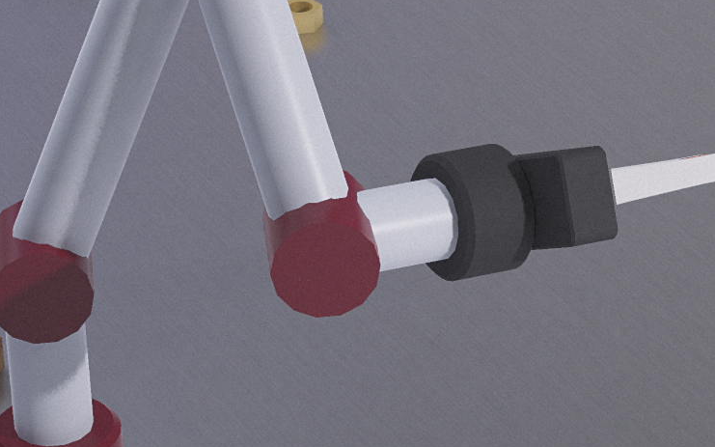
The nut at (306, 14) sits 2.84 metres from the camera.
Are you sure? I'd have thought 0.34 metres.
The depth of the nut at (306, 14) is 2.84 metres.
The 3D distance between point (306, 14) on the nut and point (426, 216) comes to 0.64 metres.
